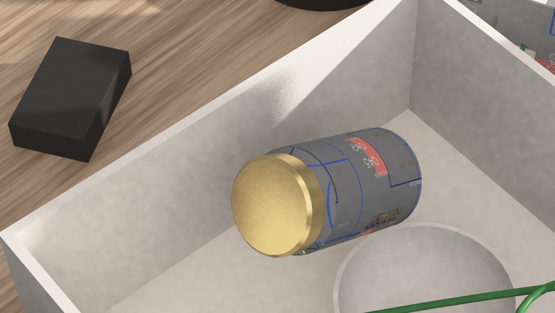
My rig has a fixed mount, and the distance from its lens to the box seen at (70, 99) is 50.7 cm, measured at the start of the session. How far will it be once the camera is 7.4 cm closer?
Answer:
43.3 cm
